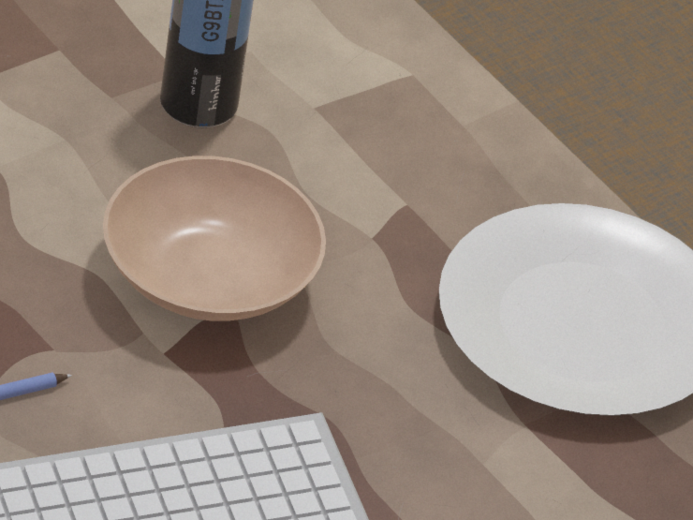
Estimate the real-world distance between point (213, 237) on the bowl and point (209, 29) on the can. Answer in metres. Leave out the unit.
0.14
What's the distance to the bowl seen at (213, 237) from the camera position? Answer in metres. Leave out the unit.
2.82
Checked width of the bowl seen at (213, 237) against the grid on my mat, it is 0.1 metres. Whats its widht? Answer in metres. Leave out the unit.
0.1
